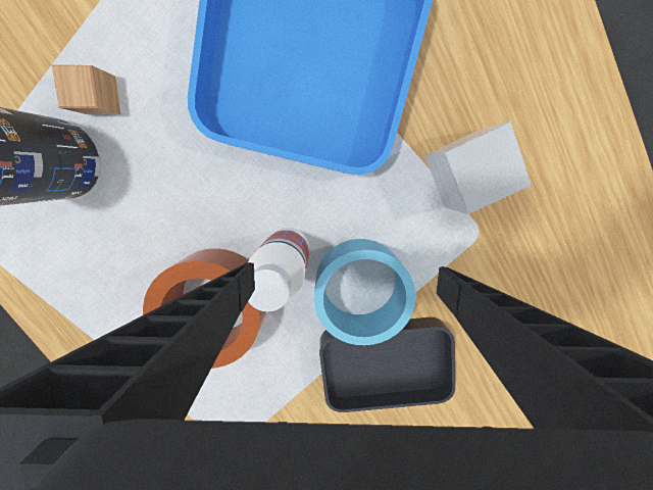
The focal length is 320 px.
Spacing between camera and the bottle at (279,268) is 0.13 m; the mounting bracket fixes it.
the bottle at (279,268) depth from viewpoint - 0.13 m
